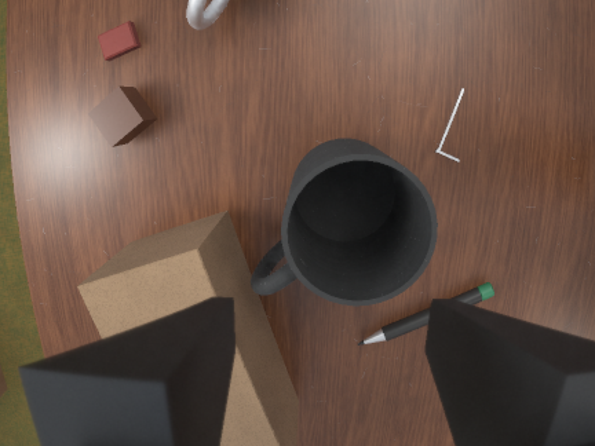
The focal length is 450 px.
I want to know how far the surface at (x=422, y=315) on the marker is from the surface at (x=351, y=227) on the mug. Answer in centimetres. 8.8
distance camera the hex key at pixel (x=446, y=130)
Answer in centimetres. 30.4
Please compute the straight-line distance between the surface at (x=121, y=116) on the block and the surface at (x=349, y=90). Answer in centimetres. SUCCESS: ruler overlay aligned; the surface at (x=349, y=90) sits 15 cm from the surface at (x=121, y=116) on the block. 15
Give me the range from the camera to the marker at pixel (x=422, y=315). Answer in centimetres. 32.3
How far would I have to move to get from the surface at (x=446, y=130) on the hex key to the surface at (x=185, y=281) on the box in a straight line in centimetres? 19.7
